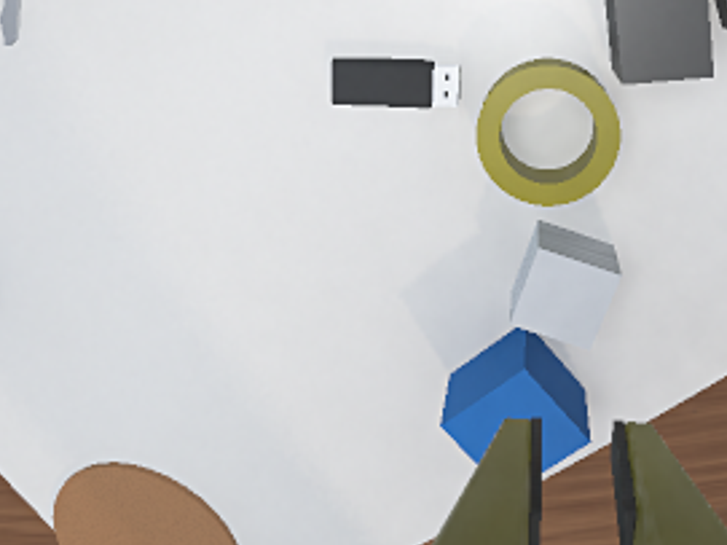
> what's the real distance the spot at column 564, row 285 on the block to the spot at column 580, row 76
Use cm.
6.9 centimeters.
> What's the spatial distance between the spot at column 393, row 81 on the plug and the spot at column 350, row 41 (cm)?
2.2 centimeters.
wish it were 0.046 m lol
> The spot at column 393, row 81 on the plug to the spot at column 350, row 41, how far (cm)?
2.2 centimeters.
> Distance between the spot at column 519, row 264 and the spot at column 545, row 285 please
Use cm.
3.1 centimeters.
